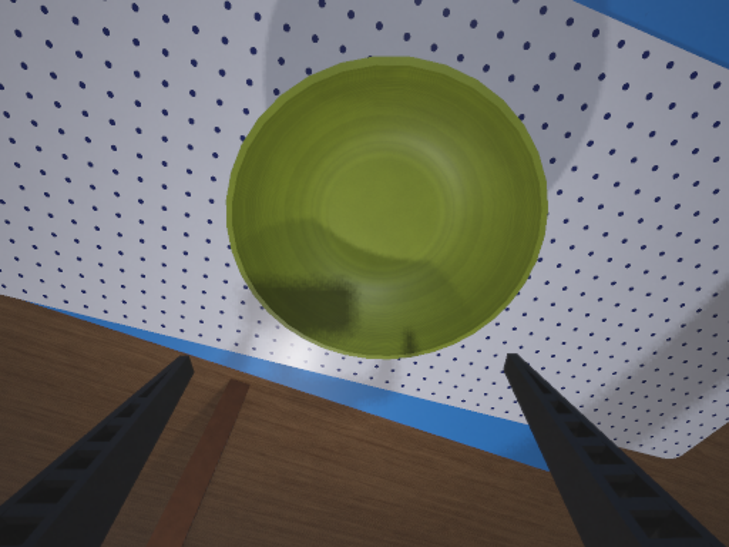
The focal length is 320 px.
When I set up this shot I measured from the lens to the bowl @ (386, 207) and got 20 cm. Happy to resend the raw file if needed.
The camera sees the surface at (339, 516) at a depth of 214.7 cm.
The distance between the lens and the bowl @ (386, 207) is 20 cm.
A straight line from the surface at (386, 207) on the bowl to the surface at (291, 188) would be 5.8 cm long.
